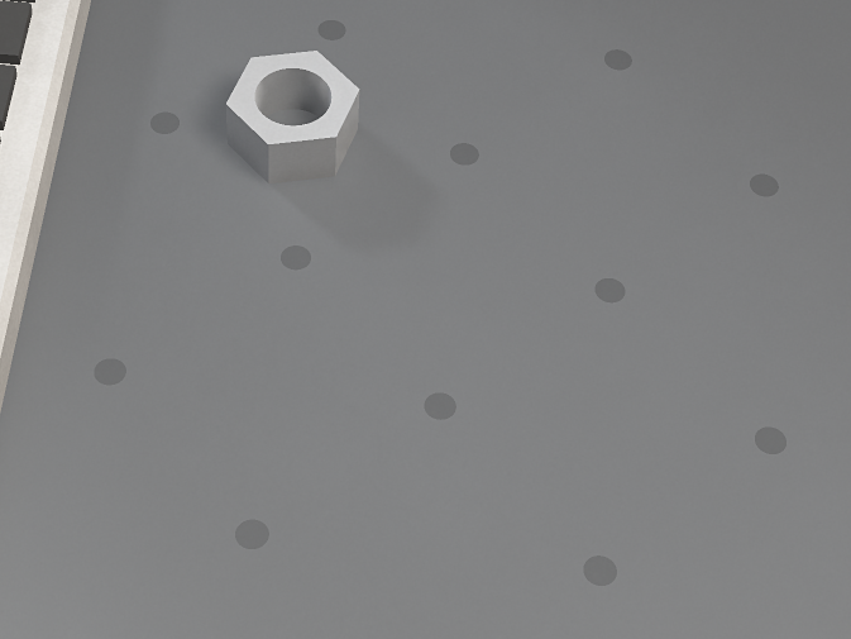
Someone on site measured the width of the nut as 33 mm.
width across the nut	33 mm
